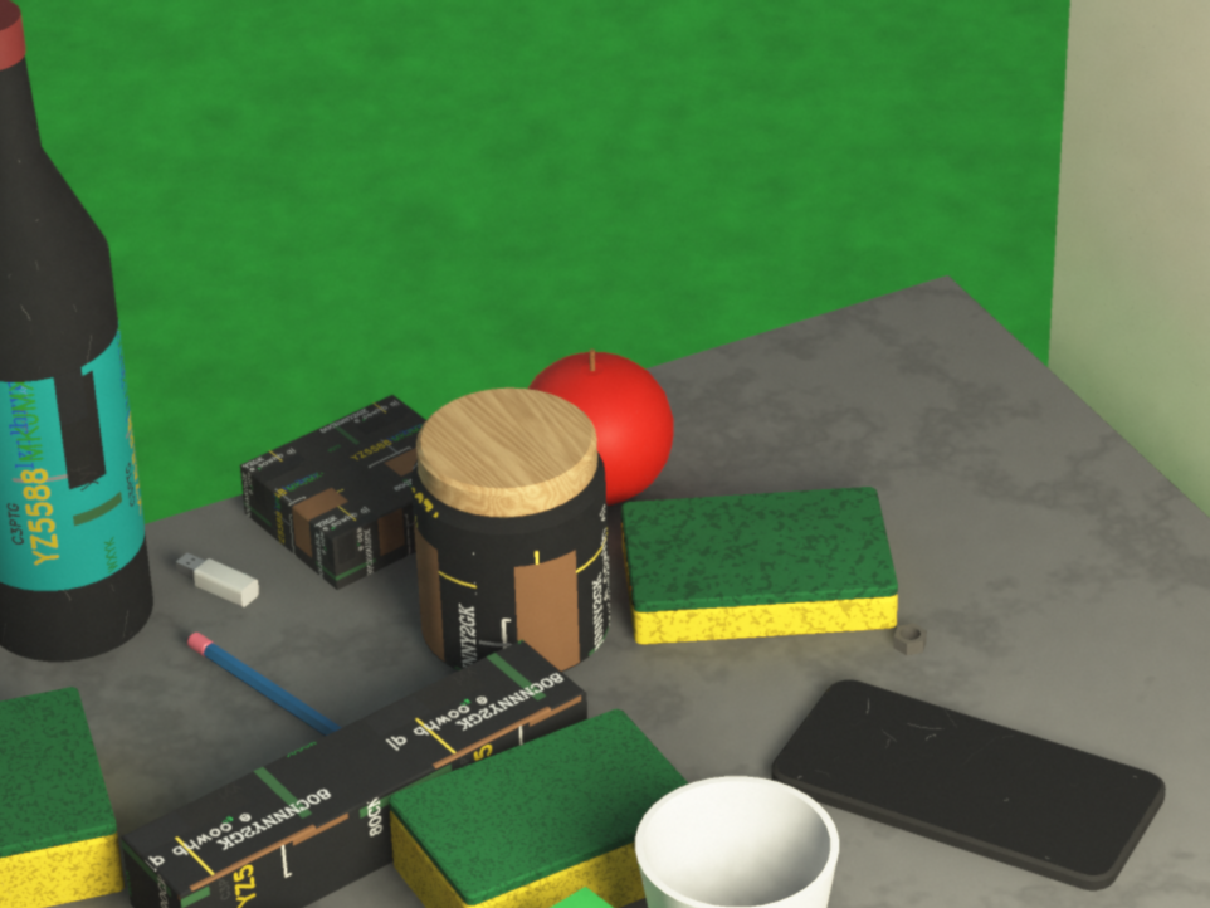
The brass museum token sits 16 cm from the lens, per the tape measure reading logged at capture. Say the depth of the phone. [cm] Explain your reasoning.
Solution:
True size ≈ 15.0 cm
Opposite edges: (796, 730), (1141, 838)
Apparent size = √((1141 - 796)² + (838 - 730)²) = 362 px
Focal length ≈ 3640 px
Distance from the camera = focal length × true size / apparent size = 3640 × 15.0 / 362 = 150.8 cm
